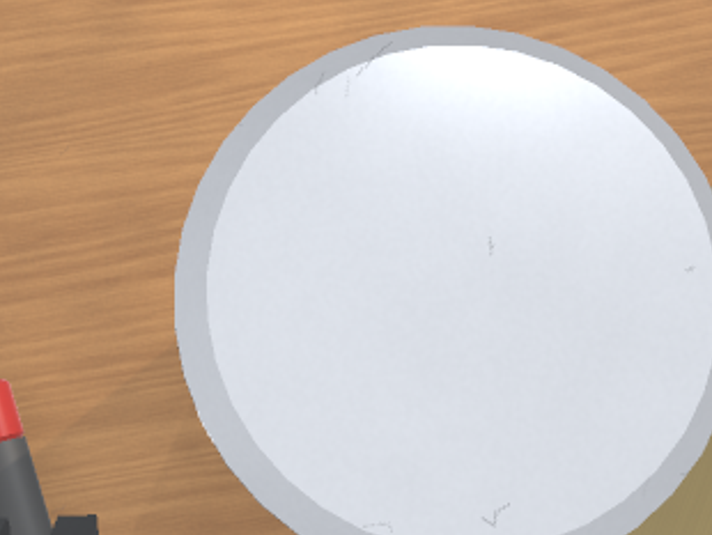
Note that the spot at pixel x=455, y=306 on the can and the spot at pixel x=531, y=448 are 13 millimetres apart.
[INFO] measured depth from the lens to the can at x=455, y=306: 95 millimetres.
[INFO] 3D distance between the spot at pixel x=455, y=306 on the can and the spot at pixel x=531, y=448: 13 millimetres.
